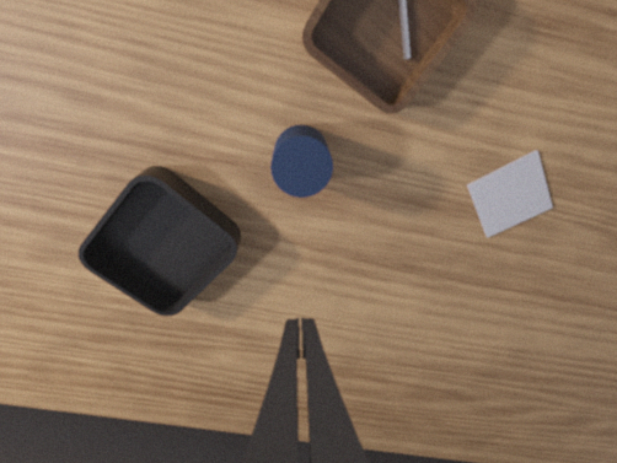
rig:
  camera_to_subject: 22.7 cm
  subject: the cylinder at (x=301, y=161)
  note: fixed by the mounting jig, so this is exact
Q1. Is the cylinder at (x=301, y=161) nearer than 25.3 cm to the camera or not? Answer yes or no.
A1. yes

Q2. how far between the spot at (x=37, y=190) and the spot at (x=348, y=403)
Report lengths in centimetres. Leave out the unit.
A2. 36.1

